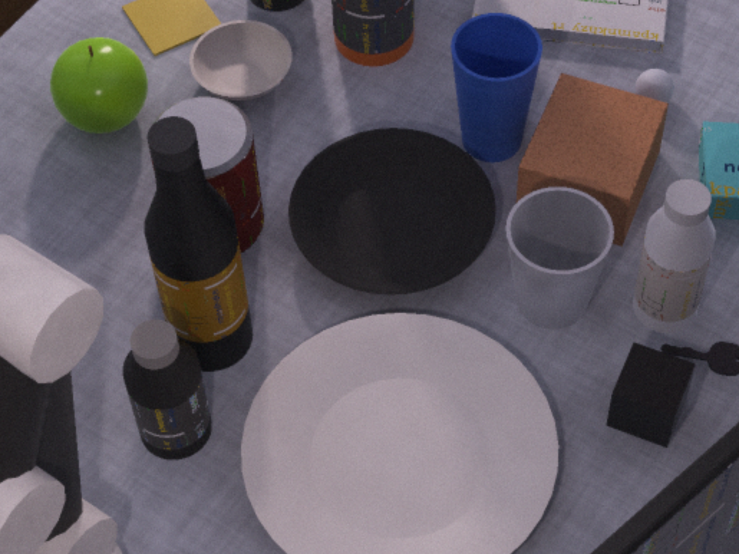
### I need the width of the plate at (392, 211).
15 cm

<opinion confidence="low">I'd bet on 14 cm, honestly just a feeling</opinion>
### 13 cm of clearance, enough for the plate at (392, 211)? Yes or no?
no

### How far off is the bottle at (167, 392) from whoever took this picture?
108 cm

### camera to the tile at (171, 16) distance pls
138 cm

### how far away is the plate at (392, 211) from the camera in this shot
126 cm

